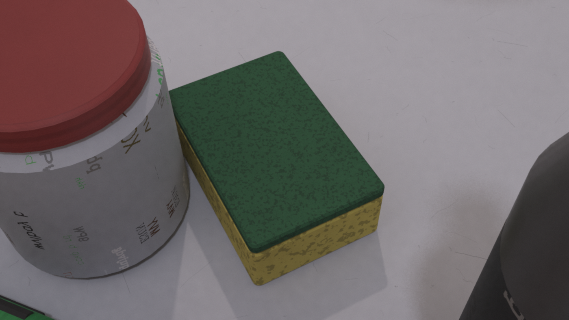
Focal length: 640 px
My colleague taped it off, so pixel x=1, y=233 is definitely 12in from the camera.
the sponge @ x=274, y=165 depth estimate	11.1in.
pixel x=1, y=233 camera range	12in.
